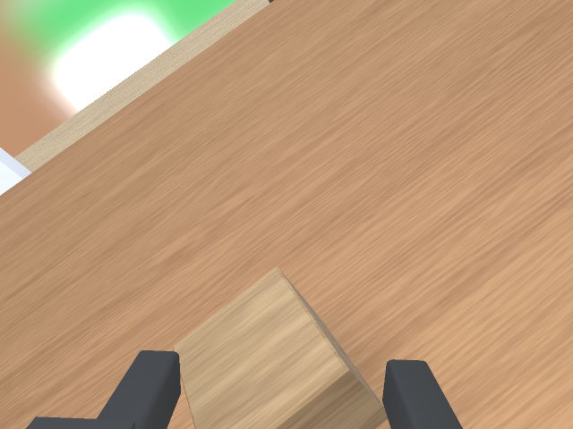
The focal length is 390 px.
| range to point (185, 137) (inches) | 15.4 |
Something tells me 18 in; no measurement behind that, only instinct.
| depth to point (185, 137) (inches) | 15.4 |
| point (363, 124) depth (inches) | 10.9 |
